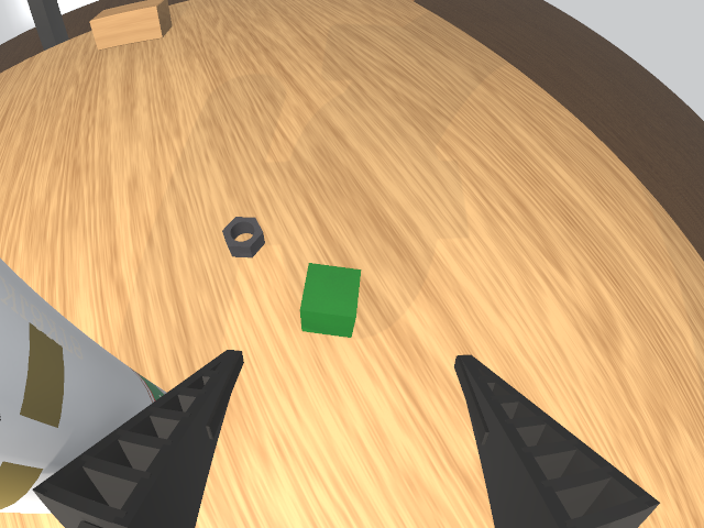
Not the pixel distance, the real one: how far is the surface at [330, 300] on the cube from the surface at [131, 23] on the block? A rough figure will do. 41 cm
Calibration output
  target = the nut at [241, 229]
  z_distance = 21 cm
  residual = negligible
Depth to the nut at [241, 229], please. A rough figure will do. 21 cm
